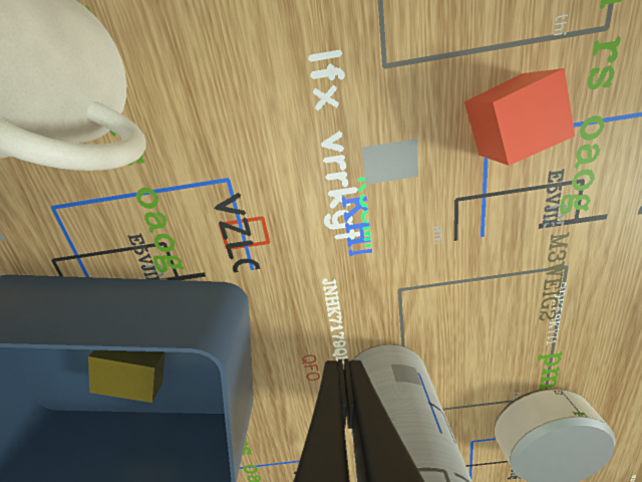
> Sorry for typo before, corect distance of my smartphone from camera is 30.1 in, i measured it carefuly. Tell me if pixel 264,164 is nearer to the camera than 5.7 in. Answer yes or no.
No
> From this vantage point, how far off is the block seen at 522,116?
6.4 in
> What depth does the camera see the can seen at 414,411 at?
8 in
